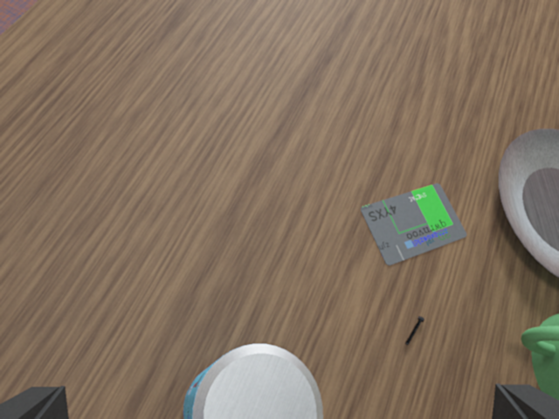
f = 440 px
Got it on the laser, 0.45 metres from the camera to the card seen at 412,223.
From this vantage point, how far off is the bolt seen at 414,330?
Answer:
The z-distance from the camera to the bolt seen at 414,330 is 0.403 metres.
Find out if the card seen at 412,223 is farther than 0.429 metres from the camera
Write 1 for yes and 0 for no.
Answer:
1
